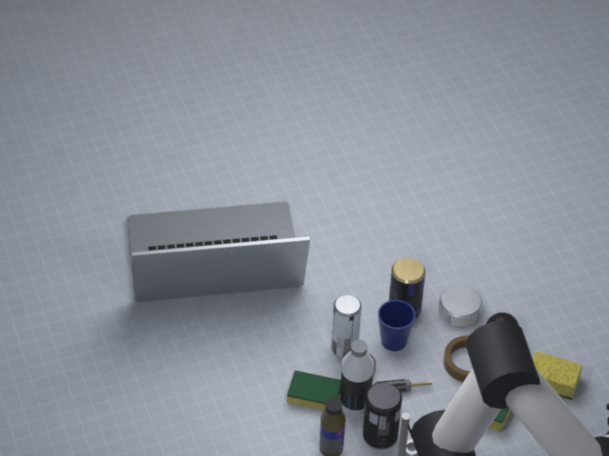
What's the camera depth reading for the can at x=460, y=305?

3.3 m

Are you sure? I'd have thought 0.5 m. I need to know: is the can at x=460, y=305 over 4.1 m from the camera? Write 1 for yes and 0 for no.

0

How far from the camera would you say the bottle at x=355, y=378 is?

3.1 m

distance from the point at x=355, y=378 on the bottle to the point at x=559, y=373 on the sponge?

0.4 m

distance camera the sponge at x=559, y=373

3.2 m

